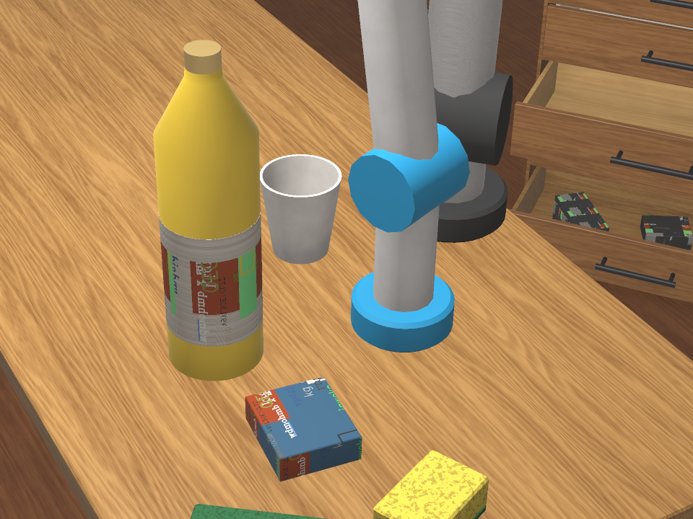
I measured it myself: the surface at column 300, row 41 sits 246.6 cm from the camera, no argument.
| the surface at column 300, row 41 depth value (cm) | 246.6 |
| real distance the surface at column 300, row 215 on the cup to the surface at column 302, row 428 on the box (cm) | 36.6 |
